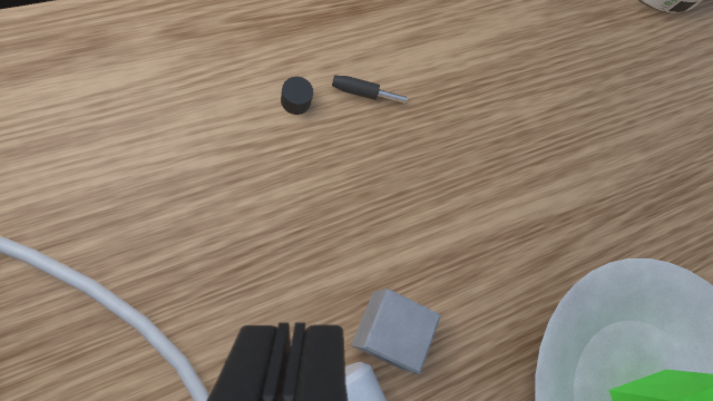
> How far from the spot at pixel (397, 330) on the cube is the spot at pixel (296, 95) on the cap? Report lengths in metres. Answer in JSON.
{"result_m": 0.13}
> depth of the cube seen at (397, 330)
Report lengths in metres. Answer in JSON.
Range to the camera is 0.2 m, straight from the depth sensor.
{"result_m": 0.2}
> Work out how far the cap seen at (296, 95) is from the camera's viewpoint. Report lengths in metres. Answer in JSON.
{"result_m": 0.237}
